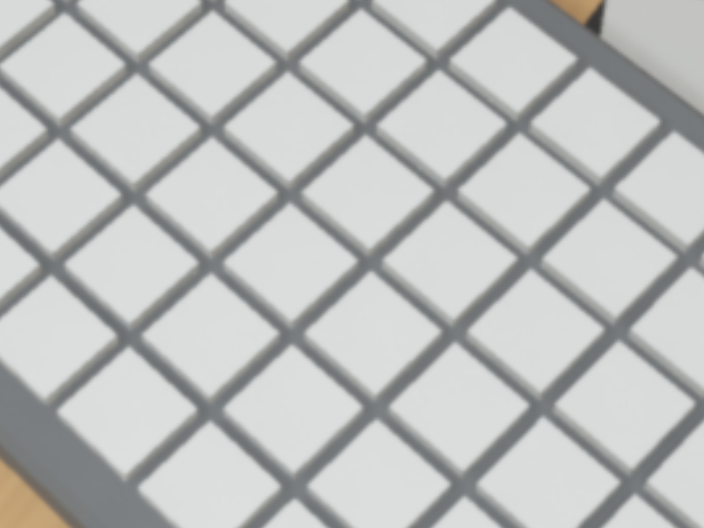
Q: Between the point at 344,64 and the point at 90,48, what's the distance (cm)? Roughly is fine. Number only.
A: 5
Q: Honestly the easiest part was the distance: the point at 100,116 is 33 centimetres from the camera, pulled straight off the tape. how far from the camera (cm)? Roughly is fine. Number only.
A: 33
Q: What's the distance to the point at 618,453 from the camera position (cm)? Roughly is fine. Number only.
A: 30
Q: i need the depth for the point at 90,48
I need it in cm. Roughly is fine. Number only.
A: 34
